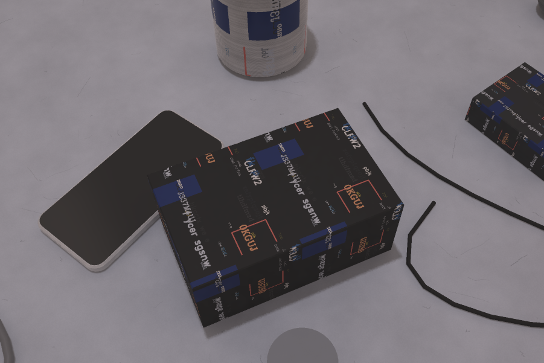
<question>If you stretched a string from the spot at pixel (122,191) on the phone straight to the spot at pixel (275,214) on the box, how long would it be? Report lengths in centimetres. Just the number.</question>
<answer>14.9</answer>
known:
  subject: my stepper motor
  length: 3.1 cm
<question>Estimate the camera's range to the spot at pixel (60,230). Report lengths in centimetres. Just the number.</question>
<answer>47.2</answer>
